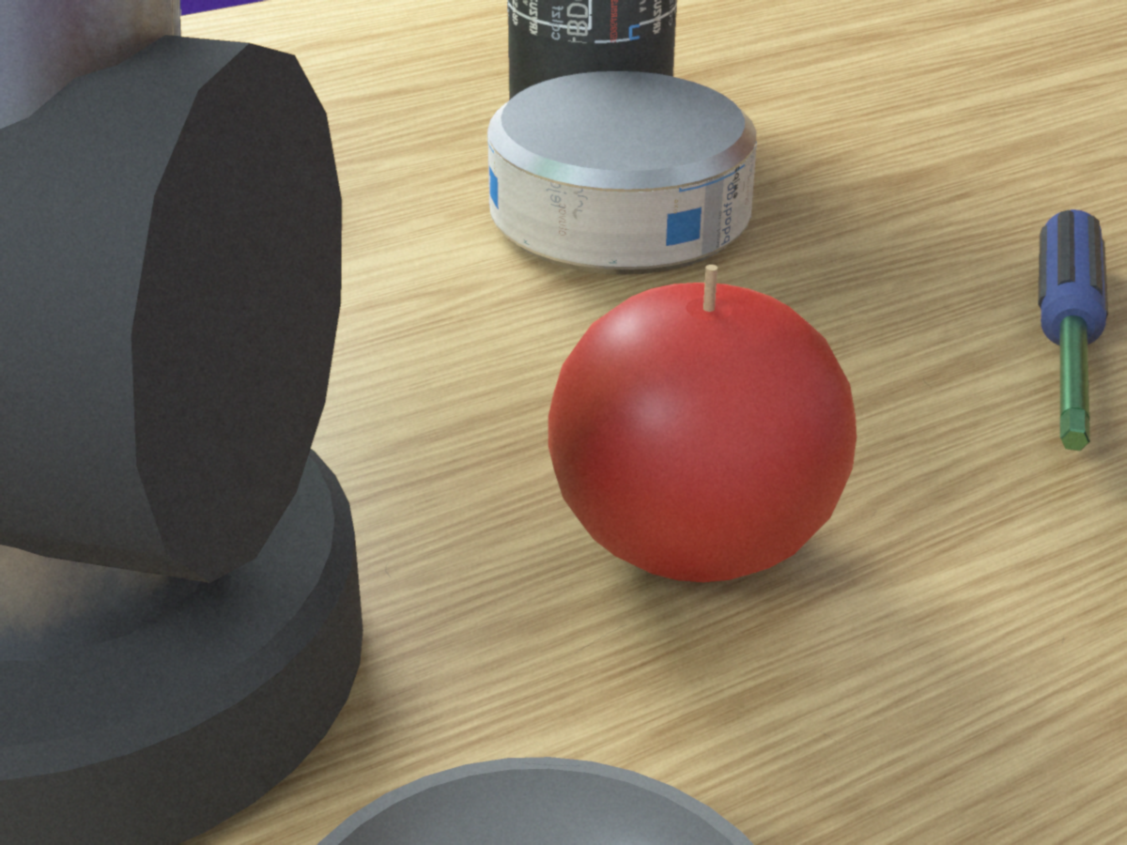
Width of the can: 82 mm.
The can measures 82 mm across.
